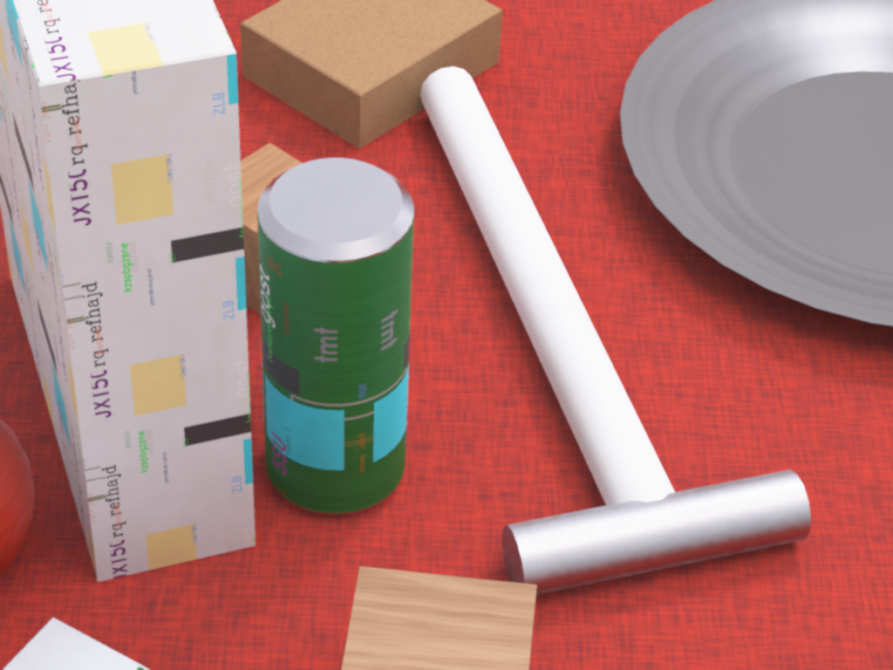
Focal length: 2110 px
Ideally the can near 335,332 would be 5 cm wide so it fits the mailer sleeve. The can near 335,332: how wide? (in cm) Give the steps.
Distance from the camera ≈ 74.1 cm
Edge pixels: (262, 336), (409, 336)
Span in pixels = 409 − 262 = 147 px
True span = distance from the camera × span in pixels ÷ focal length = 74.1 × 147 ÷ 2110 = 5.2 cm
